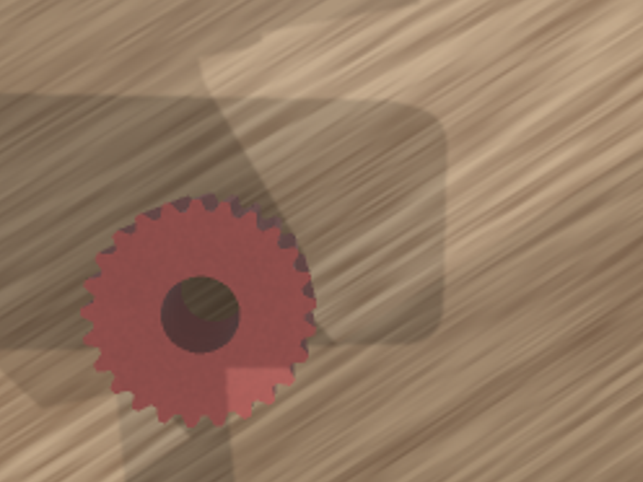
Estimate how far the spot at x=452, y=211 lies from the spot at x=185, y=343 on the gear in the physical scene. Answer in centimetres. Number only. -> 4.6
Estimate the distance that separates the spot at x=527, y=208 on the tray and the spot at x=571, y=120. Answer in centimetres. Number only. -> 1.5
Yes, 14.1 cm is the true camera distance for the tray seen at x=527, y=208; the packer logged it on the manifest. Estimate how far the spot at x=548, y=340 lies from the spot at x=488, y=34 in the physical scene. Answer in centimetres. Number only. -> 4.8
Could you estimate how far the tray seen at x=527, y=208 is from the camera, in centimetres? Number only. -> 14.1
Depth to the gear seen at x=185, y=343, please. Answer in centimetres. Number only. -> 12
